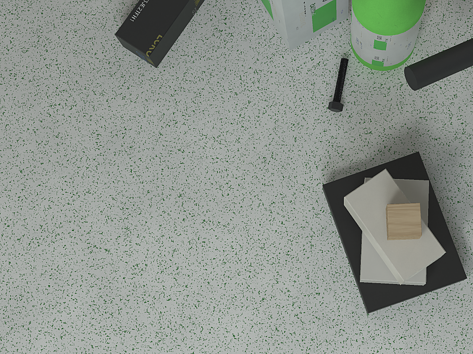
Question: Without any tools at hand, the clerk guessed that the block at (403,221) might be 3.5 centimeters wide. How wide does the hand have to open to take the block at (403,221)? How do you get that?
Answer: Depth ≈ 76.2 cm
Opposite edges: (386, 222), (420, 220)
Size in the image = sqrt((420 - 386)^2 + (222 - 220)^2) = 34 px
Focal length ≈ 930 px
Physical size = depth * size in the image / focal length = 76.2 * 34 / 930 = 2.8 cm
